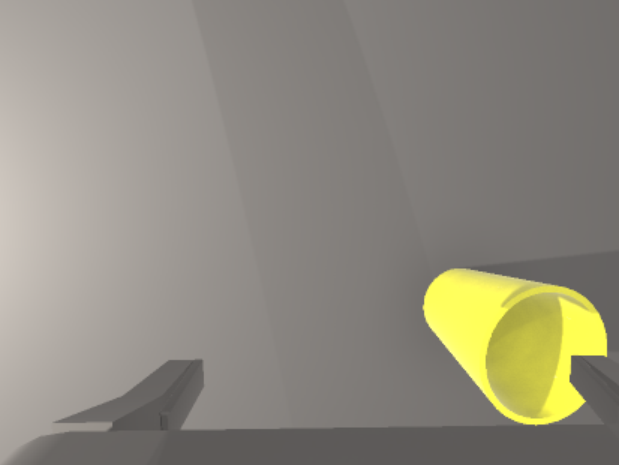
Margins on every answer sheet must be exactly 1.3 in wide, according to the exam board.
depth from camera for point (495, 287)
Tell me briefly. About 10.7 in.
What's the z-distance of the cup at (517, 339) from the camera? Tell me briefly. Looks like 12.5 in.
